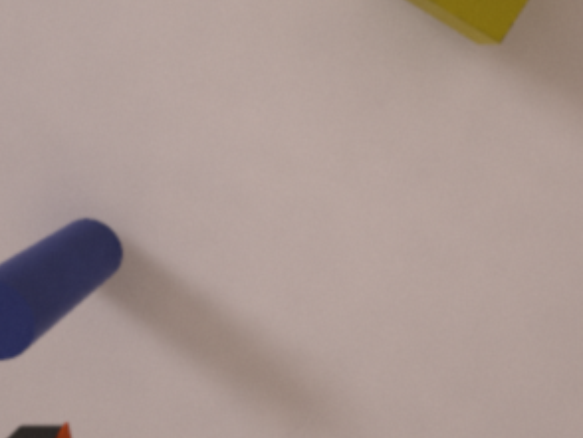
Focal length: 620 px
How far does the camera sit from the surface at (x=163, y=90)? 27.5 cm
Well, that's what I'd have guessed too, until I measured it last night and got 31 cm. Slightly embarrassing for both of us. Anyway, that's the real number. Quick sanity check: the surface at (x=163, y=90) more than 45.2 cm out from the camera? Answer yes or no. No
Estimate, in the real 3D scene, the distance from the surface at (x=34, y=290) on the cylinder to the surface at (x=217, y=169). 10.4 cm
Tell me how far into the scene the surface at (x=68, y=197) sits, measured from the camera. 33.3 cm
